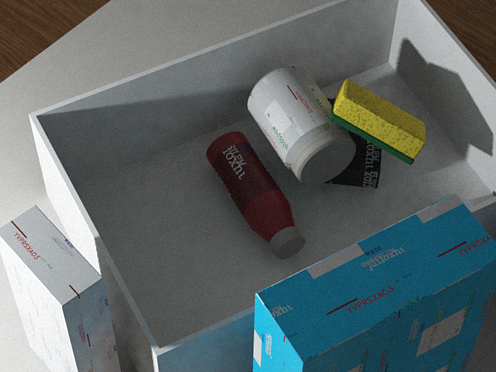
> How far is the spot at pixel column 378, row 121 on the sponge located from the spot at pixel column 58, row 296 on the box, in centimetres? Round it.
Close to 35 centimeters.
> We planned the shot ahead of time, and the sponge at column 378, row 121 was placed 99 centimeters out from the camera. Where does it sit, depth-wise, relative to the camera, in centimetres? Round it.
You said it's 99 centimeters.
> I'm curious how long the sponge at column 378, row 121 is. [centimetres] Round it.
9 centimeters end to end.
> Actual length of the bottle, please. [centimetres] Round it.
13 centimeters end to end.
